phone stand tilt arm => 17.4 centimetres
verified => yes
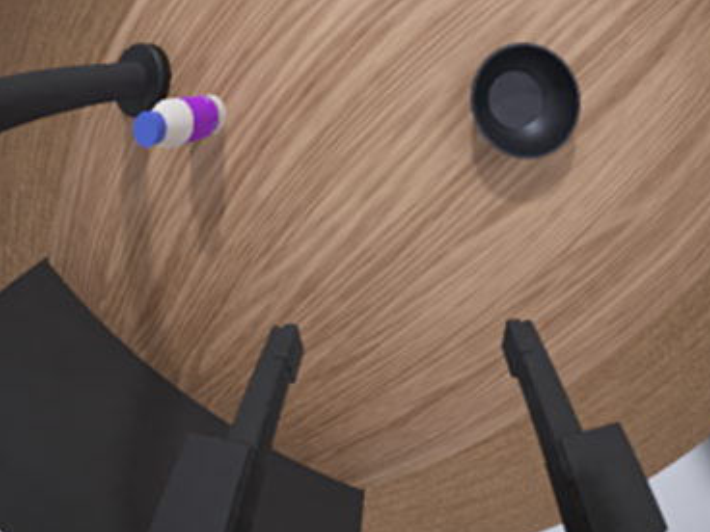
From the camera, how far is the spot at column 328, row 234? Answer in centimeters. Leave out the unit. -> 37.7
